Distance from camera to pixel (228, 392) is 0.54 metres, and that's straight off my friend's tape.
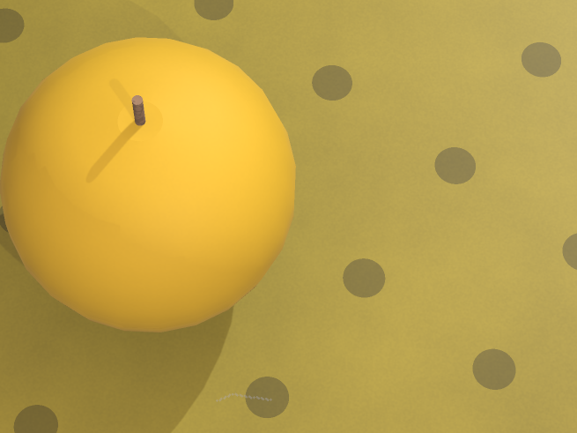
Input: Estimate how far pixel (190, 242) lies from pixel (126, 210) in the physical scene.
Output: Roughly 0.02 metres.
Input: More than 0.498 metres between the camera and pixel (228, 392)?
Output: Yes.
